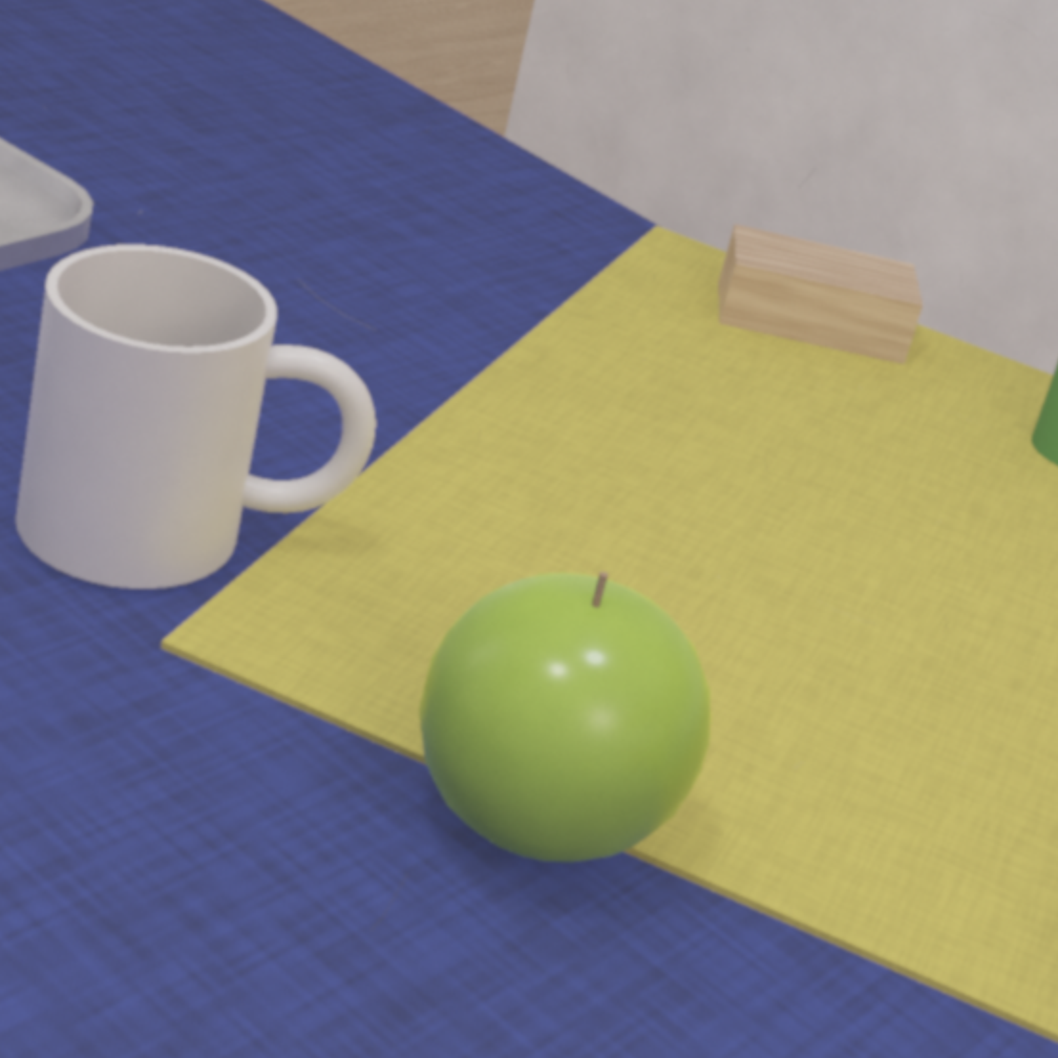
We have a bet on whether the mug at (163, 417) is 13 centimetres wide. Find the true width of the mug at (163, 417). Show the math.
Distance ≈ 69.5 cm
Endpoints: (31, 402), (372, 446)
Size in pixels = √((372 − 31)² + (446 − 402)²) = 344 px
Focal length ≈ 2250 px
True size = distance × size in pixels ÷ focal length = 69.5 × 344 ÷ 2250 = 10.6 cm
